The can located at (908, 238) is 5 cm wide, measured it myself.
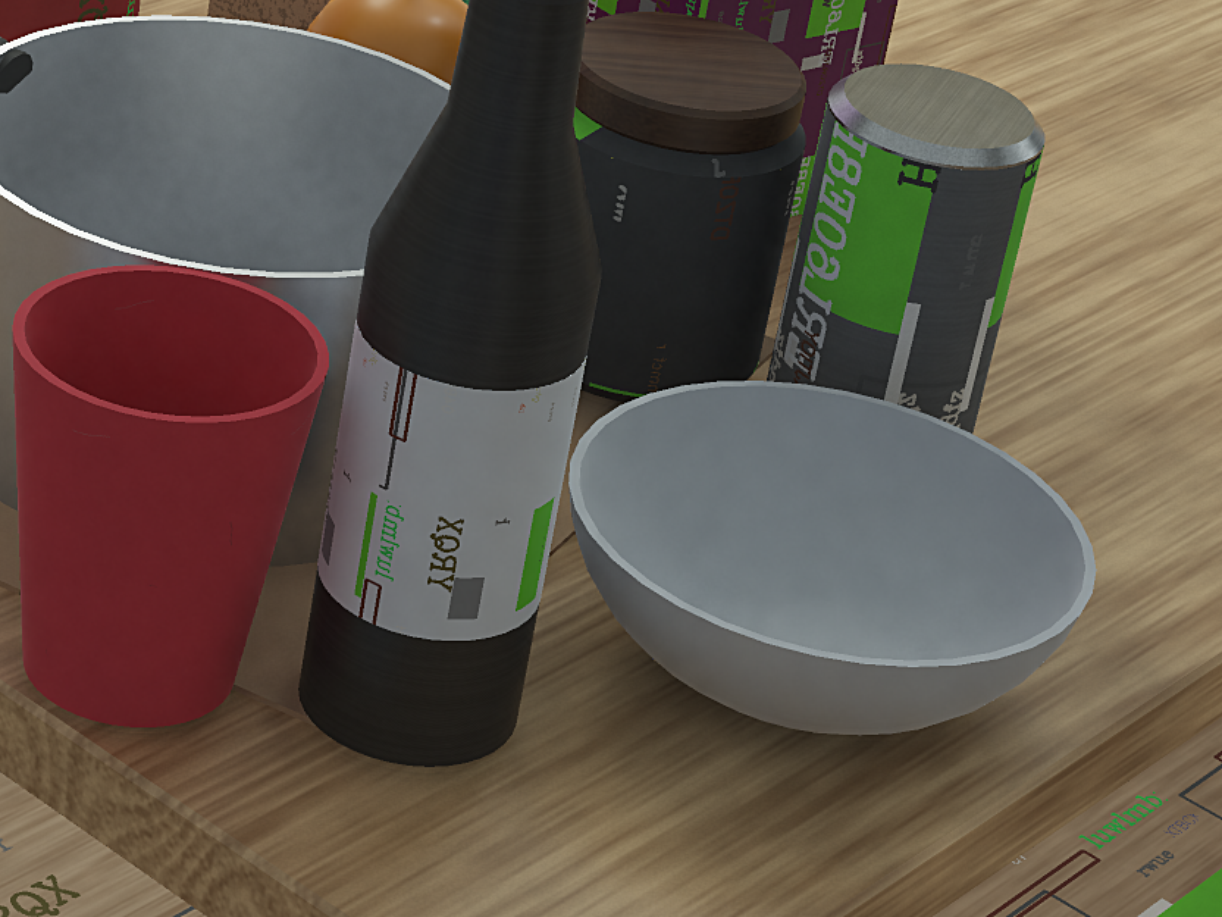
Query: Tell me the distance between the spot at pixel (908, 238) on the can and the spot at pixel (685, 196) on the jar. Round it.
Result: 6 cm
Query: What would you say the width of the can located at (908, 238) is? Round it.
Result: That's given as 5 cm.
